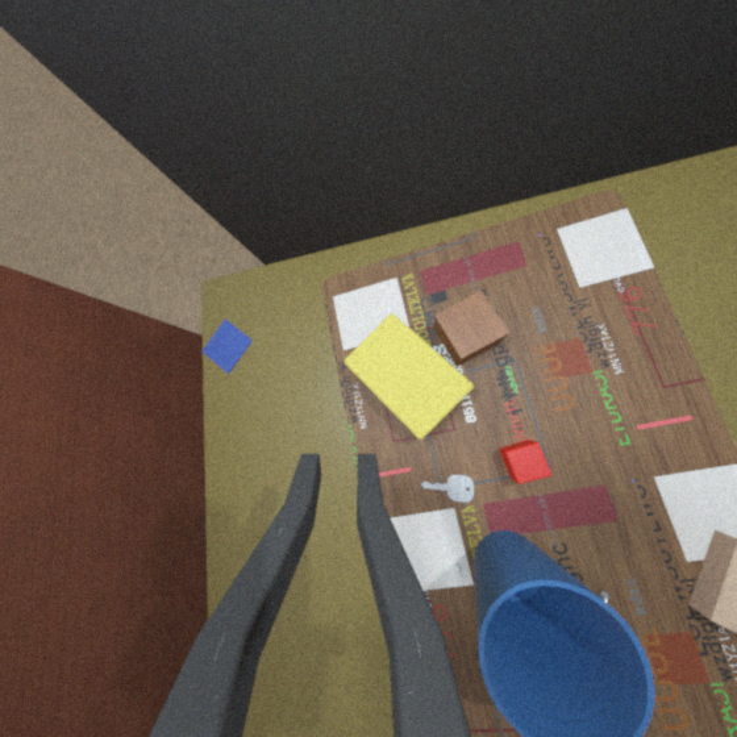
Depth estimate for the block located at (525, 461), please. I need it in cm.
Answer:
Roughly 25.8 centimeters
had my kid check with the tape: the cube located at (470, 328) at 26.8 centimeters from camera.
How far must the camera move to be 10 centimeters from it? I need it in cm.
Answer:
16.8 centimeters
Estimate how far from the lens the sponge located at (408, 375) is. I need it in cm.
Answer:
Roughly 28.3 centimeters
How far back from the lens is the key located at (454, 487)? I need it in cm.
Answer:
Roughly 29.1 centimeters
